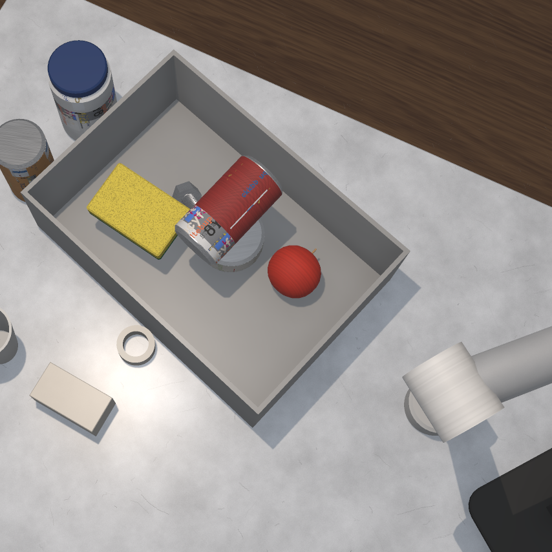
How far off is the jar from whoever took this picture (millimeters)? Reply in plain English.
Around 1103 mm.
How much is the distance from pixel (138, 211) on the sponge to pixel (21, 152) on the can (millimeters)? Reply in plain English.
approx 156 mm
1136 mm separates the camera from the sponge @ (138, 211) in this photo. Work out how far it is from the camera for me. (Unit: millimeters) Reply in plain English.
1136 mm, going by the figure you gave.
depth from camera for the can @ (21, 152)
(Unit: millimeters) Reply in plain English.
The camera is 1104 mm from the can @ (21, 152).
